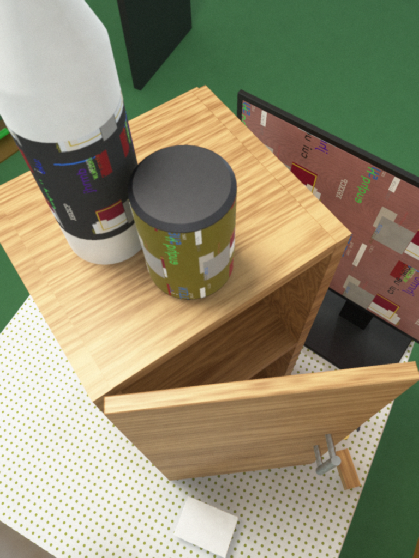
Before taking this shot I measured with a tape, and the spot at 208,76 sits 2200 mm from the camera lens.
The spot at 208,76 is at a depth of 2200 mm.
